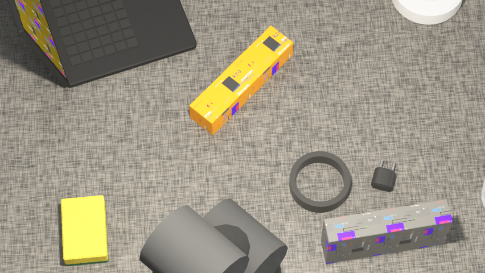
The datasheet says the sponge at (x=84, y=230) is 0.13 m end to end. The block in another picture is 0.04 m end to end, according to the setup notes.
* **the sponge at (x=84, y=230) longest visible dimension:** 0.13 m
